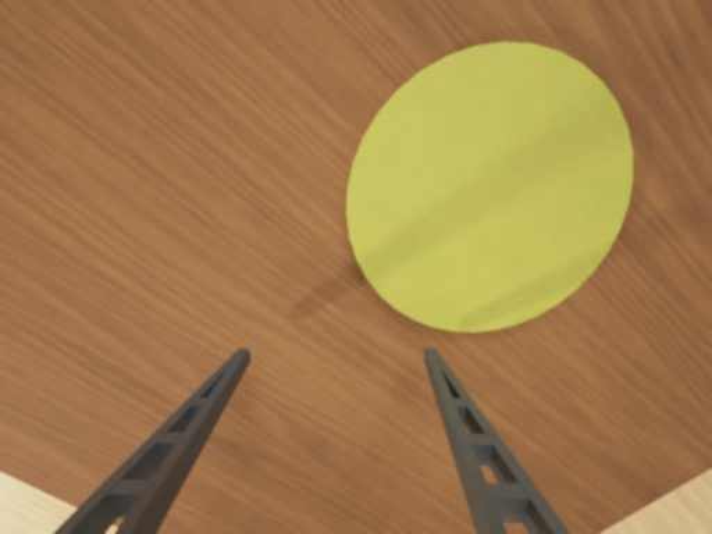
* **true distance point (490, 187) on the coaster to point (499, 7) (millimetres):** 50
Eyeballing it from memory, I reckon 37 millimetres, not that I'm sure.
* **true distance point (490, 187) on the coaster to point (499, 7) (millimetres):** 50
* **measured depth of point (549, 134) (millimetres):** 90
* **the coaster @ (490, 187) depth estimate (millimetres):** 95
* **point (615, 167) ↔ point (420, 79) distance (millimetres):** 69
